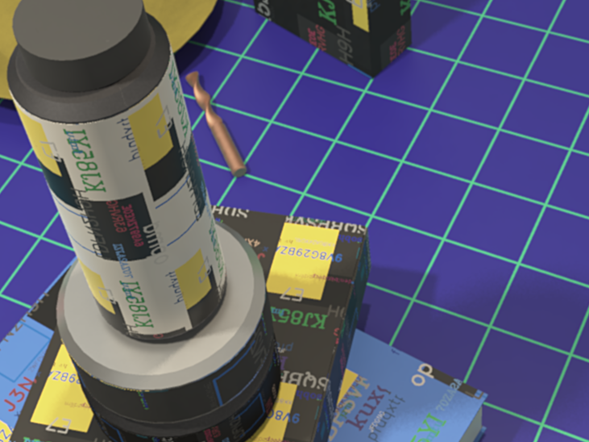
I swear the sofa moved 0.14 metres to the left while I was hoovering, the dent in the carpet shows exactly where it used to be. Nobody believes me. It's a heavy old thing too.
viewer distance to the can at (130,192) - 0.404 metres
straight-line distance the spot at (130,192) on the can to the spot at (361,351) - 0.214 metres
